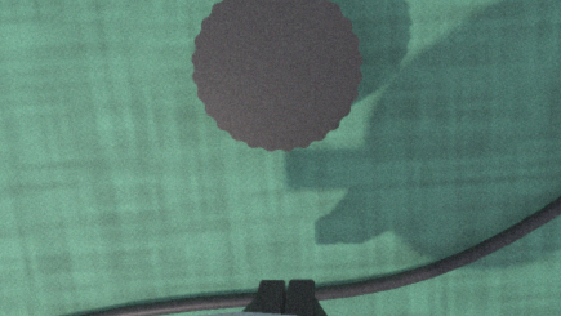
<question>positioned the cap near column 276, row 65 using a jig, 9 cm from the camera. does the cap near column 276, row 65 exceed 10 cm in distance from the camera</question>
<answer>no</answer>
